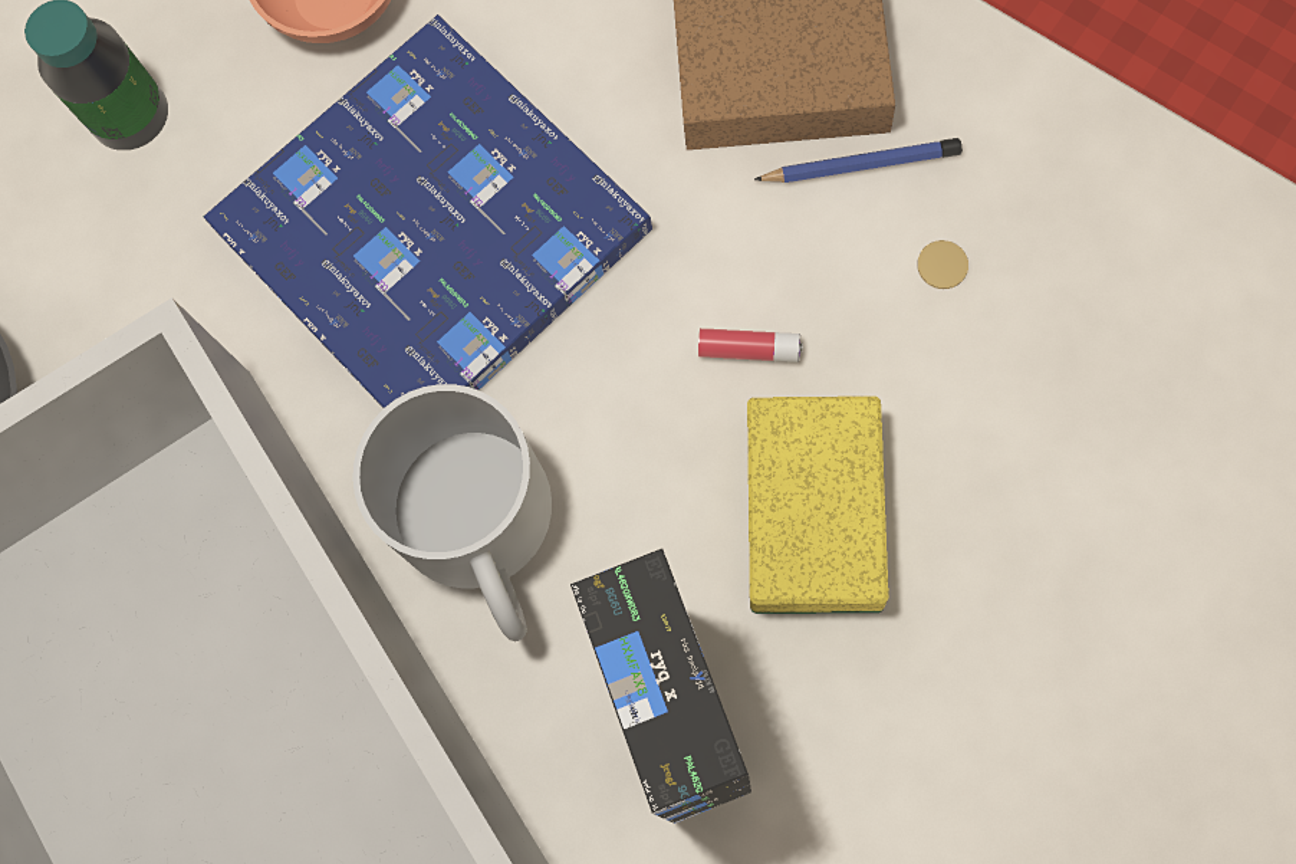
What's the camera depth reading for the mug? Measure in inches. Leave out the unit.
32.7
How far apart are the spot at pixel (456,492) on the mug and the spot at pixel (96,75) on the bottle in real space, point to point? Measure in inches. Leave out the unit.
10.6
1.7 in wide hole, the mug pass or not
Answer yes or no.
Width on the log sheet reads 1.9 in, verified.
No
